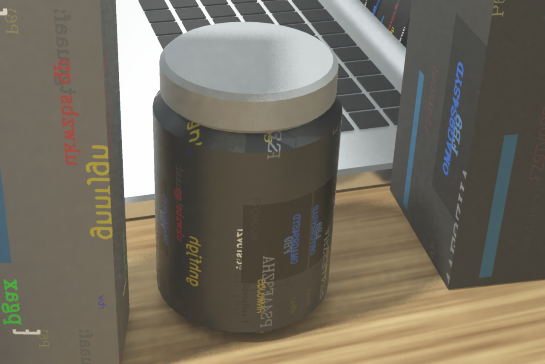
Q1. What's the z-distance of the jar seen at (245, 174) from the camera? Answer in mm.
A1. 355 mm.

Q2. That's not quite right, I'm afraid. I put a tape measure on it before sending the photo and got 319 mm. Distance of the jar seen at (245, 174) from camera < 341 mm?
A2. Yes.

